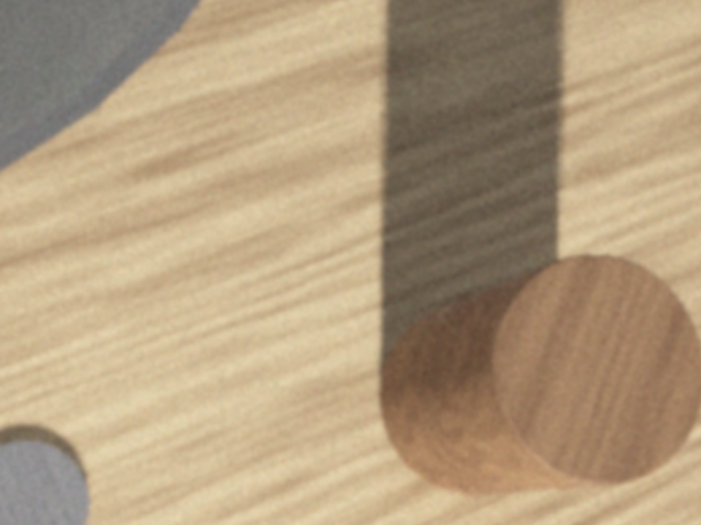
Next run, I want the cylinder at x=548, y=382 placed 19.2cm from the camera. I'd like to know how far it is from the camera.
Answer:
The depth is 20.4cm.
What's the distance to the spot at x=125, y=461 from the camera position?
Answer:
I'd say 23.5cm.
